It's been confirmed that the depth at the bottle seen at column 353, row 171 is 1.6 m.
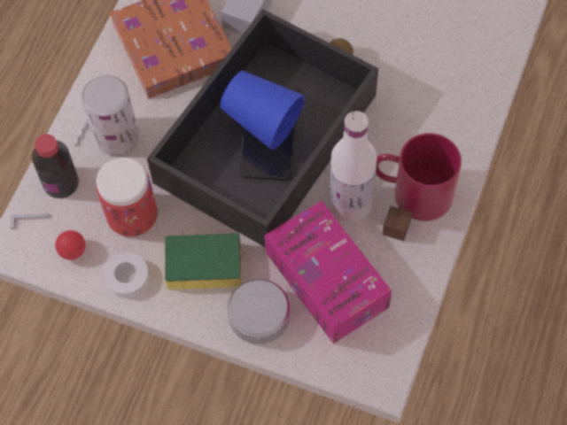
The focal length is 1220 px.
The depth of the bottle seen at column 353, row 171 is 1.6 m.
